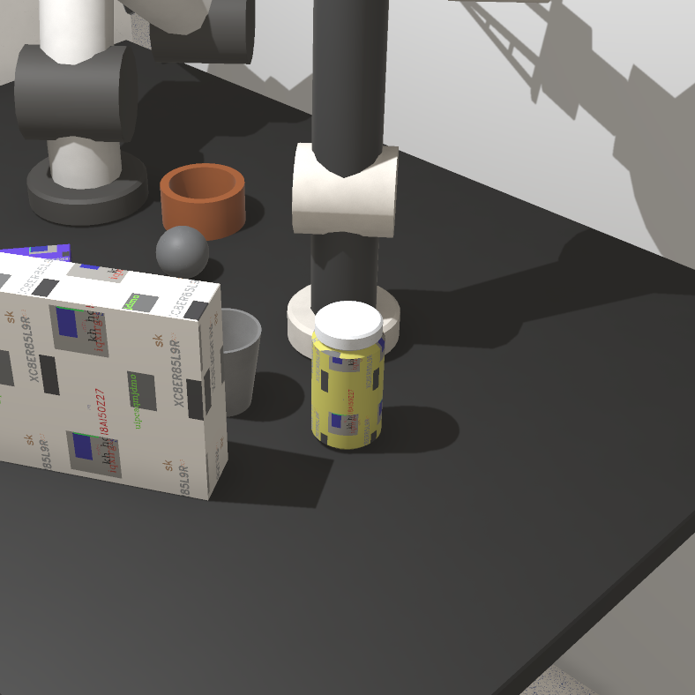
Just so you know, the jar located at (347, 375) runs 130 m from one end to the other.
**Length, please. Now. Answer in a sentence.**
I think there's been a mix-up: it looks like 131 millimetres, not 130 m.

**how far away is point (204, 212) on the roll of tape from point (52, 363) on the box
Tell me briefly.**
Looks like 419 millimetres.

